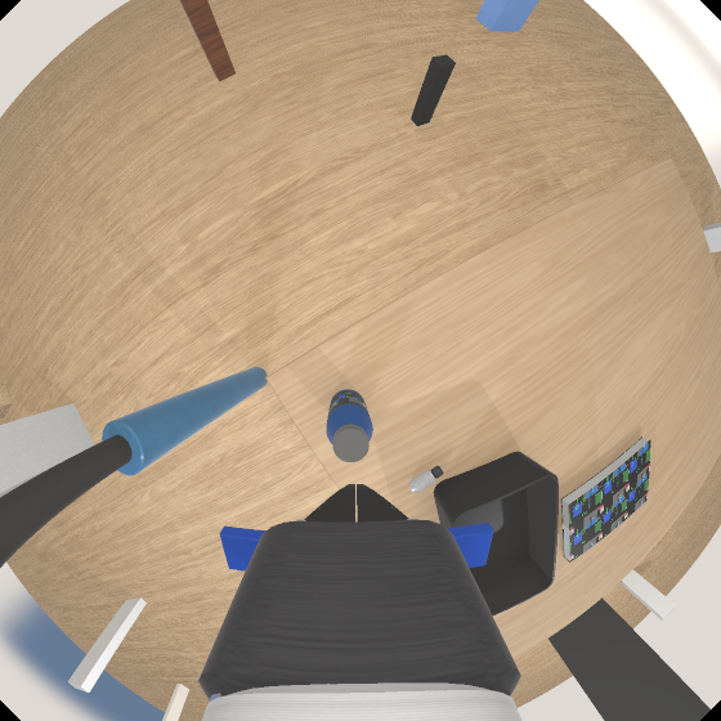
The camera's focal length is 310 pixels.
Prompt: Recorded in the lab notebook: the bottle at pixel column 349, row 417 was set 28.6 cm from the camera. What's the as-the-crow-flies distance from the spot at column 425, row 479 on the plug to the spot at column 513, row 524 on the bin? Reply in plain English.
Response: 21.6 cm

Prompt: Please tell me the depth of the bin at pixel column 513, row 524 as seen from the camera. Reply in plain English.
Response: It's 44.1 cm away.

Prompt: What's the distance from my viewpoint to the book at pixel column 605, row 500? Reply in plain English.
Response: The depth is 43.1 cm.

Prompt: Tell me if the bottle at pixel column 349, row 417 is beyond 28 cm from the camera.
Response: yes

